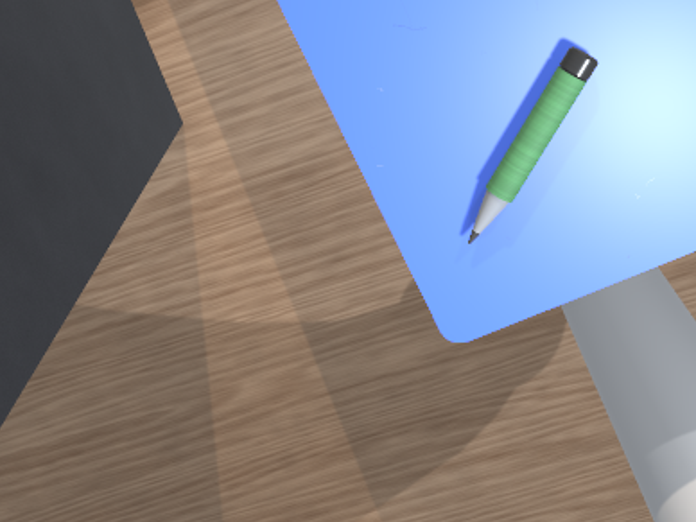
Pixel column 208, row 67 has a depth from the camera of 102 cm.
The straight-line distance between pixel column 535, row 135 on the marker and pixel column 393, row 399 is 84 cm.
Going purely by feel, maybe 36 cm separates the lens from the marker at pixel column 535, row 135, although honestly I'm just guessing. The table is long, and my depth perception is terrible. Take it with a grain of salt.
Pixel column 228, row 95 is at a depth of 103 cm.
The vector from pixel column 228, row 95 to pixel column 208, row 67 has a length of 4 cm.
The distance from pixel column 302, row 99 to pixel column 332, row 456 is 46 cm.
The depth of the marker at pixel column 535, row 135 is 38 cm.
